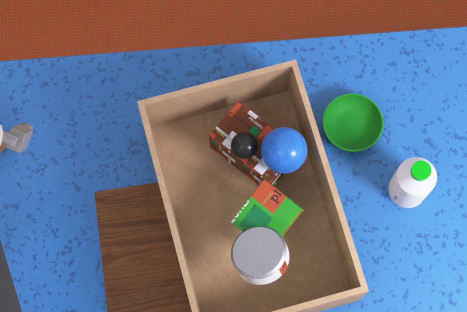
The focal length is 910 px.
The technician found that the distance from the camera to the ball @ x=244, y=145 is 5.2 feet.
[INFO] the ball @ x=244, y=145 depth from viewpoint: 5.2 feet
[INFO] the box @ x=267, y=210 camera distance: 5.2 feet
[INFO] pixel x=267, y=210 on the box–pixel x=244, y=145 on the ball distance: 0.4 feet
